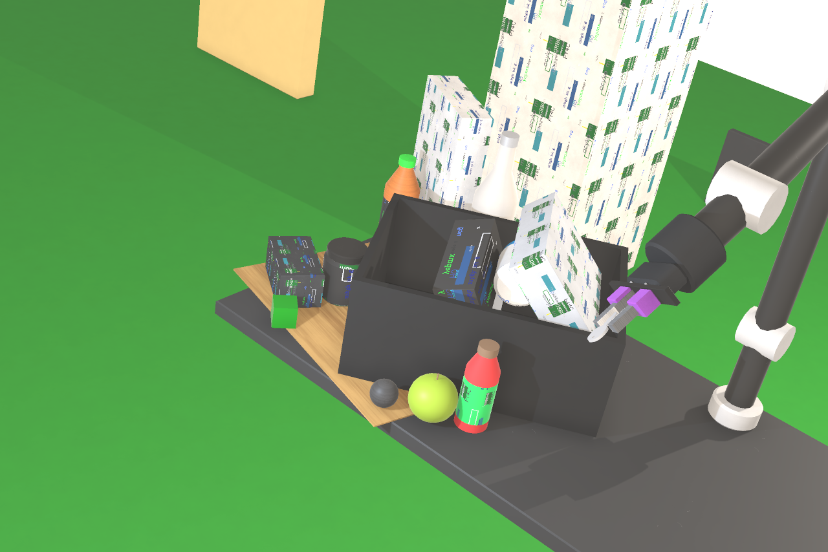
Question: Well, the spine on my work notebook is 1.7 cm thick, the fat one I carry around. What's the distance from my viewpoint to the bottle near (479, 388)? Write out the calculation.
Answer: Actual size ≈ 5.0 cm
Endpoints: (462, 381), (496, 390)
Size in pixels = √((496 - 462)² + (390 - 381)²) = 35 px
Focal length ≈ 1070 px
Depth = focal length × actual size / size in pixels = 1070 × 5.0 / 35 = 152.9 cm
